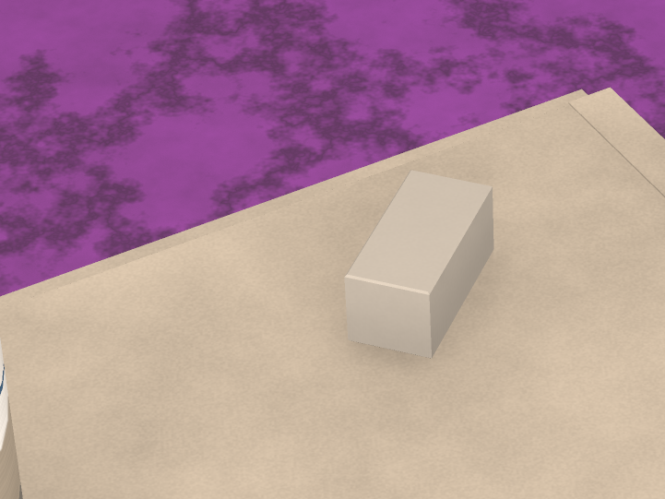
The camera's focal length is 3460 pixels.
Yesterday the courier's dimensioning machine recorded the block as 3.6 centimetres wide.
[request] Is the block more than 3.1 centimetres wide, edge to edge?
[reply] Yes
